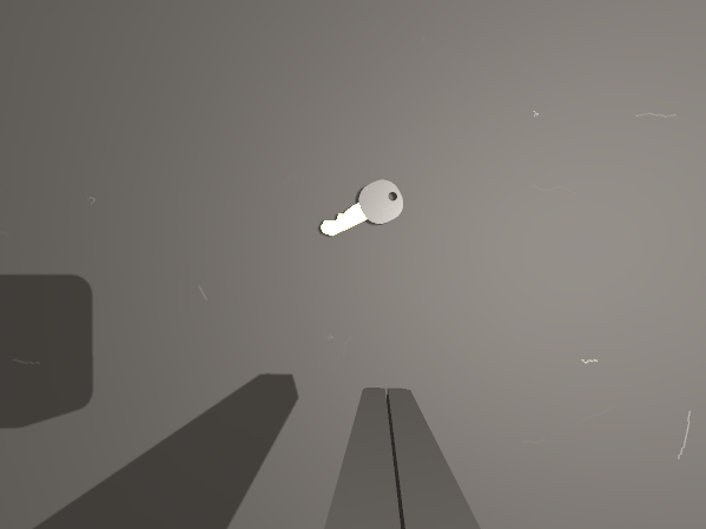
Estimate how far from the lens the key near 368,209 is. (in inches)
7 inches

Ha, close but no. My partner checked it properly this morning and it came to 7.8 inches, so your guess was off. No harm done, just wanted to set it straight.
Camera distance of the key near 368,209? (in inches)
7.8 inches

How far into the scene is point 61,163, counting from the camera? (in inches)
7.7 inches

